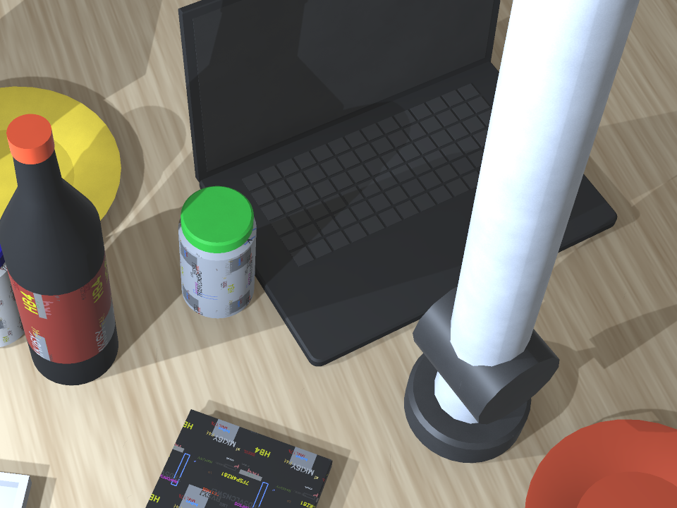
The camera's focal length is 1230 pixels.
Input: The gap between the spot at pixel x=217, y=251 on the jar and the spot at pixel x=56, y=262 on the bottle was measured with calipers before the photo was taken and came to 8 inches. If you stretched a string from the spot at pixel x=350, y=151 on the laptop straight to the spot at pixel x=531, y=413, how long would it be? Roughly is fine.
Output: 16 inches
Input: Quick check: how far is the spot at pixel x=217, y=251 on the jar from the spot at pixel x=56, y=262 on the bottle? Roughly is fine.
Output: 8 inches
